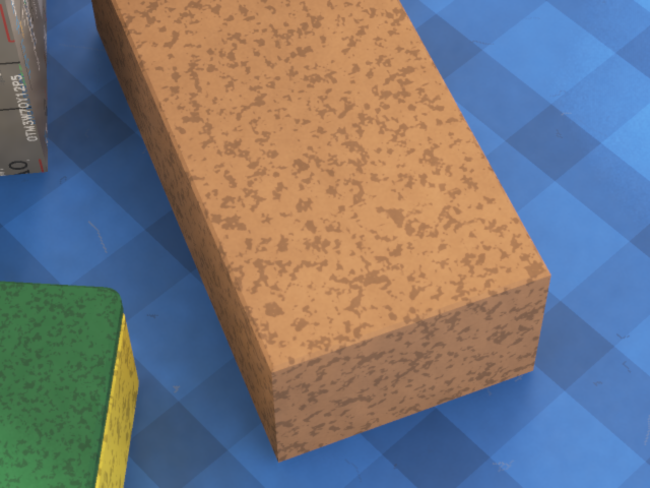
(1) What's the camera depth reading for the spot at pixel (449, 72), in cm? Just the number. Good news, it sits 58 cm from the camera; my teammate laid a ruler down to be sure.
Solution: 58
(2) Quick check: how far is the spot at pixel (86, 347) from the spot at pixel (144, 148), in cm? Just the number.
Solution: 11.7
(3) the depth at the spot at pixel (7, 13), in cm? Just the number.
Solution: 49.2
